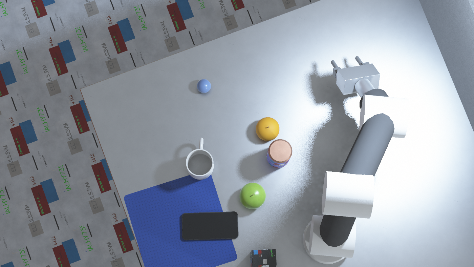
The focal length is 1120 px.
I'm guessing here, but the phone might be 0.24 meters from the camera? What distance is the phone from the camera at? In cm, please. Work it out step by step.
Real span ≈ 15.7 cm
Edges: (182, 226), (238, 225)
Span in the image = √((238 − 182)² + (226 − 225)²) = 56 px
Distance = focal length × real span ÷ span in the image = 1120 × 15.7 ÷ 56 = 314.0 cm
